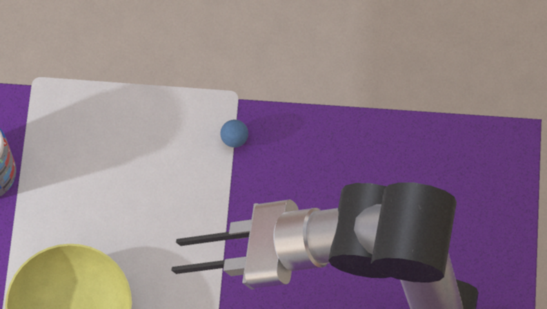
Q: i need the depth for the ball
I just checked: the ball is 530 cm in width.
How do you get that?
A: 530 cm can't be right, so I'll go by the picture.
Real size ≈ 3.8 cm
Edges: (220, 133), (248, 133)
Size in the image = 248 - 220 = 28 px
Focal length ≈ 2080 px
Distance from the camera = focal length · real size / size in the image = 2080 · 3.8 / 28 = 282.3 cm
